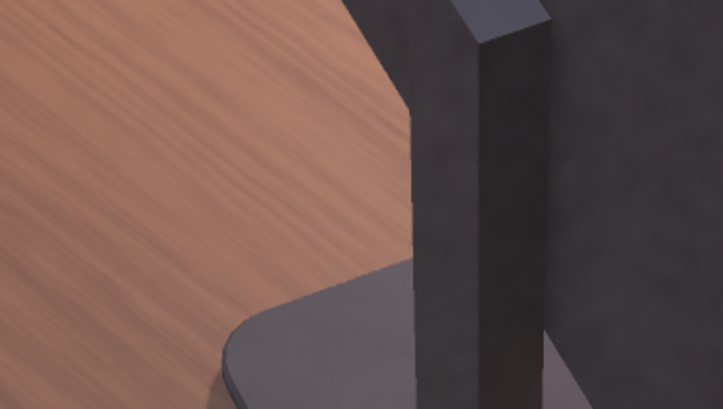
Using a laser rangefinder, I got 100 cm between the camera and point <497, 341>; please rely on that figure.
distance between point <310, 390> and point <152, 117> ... 13.6 cm
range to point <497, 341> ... 100 cm
